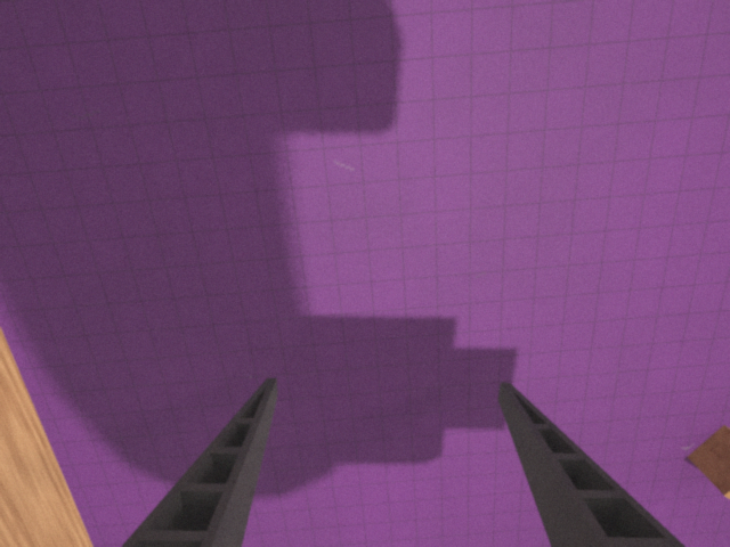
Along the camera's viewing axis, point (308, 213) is 12.5 centimetres out.
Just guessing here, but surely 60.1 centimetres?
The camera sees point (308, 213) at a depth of 12.5 centimetres.
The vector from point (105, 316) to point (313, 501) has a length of 9.7 centimetres.
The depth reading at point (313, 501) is 16.3 centimetres.
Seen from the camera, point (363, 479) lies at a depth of 16 centimetres.
